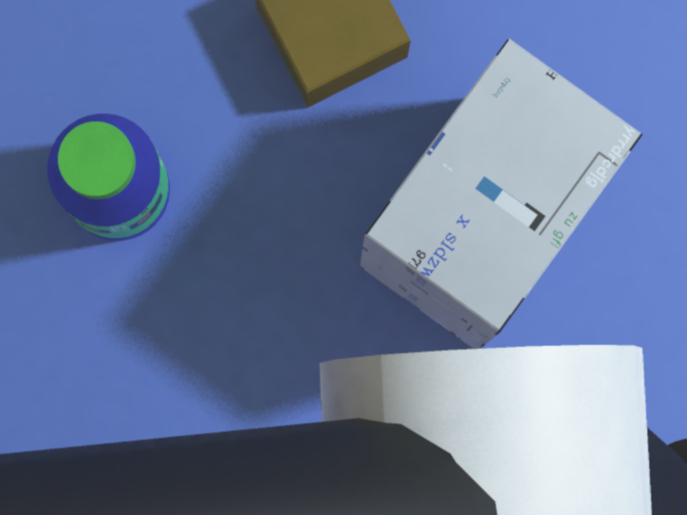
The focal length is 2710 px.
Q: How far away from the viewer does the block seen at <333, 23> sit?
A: Around 115.7 cm.
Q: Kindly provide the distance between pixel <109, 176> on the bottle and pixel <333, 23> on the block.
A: Around 13.3 cm.
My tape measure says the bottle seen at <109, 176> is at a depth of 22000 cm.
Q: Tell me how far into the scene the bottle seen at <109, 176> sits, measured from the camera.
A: 22000 cm can't be right. It looks like about 108.5 cm.
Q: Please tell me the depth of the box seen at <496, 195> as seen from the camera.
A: Around 103.9 cm.
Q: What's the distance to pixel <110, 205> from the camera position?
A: Around 110.6 cm.
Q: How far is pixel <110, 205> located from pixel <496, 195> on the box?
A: Around 16.8 cm.
